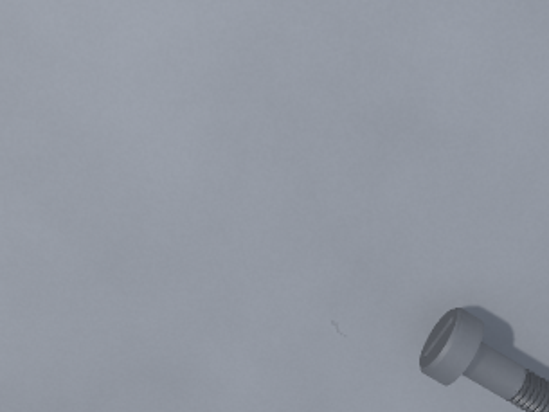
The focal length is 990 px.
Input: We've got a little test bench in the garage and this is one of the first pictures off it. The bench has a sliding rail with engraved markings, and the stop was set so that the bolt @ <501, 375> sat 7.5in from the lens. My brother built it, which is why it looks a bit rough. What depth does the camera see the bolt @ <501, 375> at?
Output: 7.5in.
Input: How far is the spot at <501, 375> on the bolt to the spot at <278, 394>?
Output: Approximately 1.9in.
